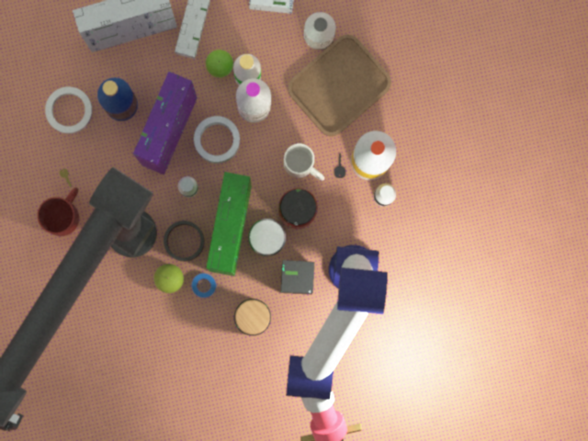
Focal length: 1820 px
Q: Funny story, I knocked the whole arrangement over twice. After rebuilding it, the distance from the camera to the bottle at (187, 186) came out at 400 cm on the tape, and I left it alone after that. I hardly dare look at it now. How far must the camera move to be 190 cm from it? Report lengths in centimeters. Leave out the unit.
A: 210
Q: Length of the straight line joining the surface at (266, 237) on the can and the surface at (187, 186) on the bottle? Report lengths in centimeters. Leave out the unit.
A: 21
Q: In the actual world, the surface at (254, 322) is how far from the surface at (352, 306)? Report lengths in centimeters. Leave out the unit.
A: 47
